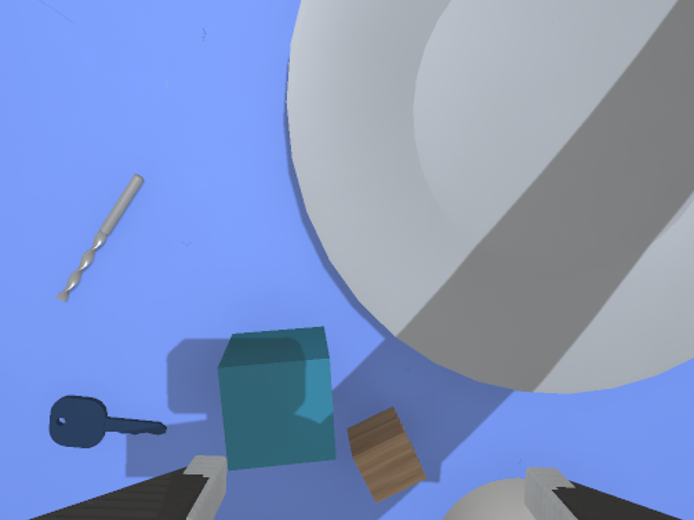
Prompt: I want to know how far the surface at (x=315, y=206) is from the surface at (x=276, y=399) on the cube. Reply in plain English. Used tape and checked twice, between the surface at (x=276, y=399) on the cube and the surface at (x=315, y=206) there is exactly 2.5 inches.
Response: Using the given value, 2.5 inches.

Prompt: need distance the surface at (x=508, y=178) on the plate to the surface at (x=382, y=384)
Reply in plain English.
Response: Straight line: 3.6 inches.

